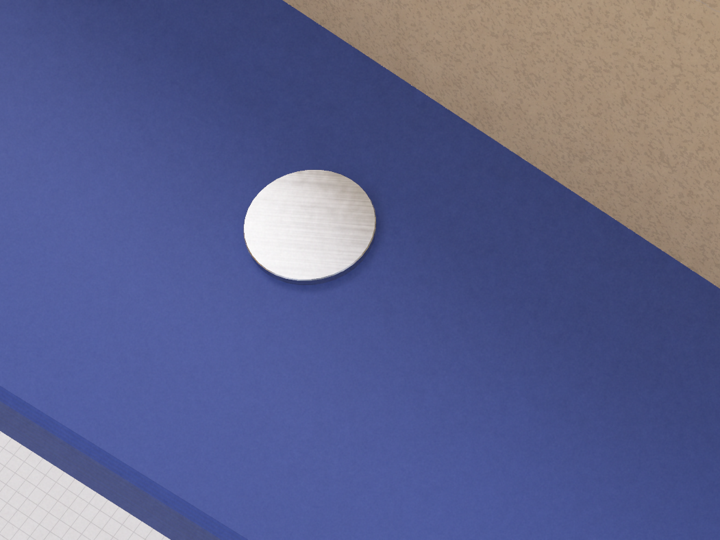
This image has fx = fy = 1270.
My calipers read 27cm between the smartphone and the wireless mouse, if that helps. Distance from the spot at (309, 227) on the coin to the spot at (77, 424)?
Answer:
I'd say 5.7cm.
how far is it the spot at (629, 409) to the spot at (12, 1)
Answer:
Looks like 16.5cm.
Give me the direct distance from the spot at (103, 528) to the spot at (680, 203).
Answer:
Estimated: 102.1cm.
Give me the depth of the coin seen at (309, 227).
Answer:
About 24.4cm from the camera.
